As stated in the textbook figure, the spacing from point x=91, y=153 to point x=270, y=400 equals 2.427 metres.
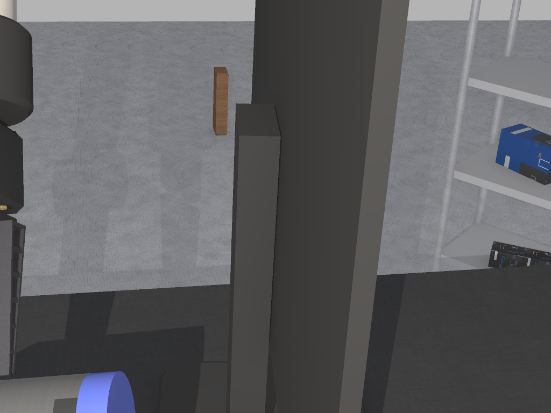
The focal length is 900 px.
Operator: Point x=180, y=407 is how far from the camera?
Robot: 0.673 metres.
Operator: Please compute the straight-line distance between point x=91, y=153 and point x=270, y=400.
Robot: Using the given value, 2.427 metres.
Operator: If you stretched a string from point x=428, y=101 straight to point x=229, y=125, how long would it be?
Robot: Straight line: 0.868 metres.
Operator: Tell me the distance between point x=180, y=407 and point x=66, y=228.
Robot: It comes to 1.94 metres.
